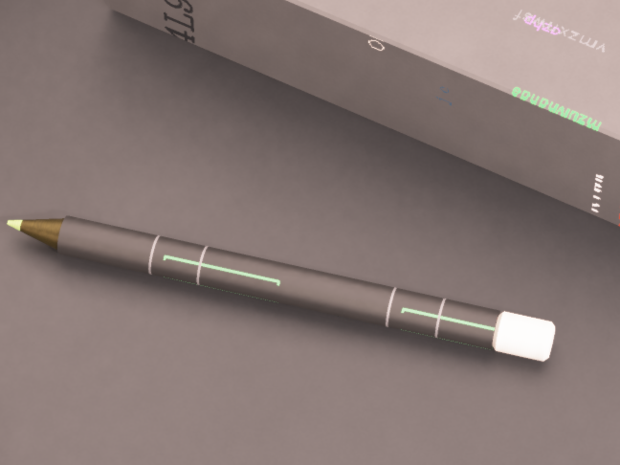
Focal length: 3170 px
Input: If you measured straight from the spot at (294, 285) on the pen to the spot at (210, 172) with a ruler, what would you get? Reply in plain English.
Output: roughly 45 millimetres
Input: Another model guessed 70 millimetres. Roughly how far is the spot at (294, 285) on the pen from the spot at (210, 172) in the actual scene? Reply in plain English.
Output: About 45 millimetres apart.
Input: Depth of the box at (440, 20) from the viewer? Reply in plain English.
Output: Close to 763 millimetres.
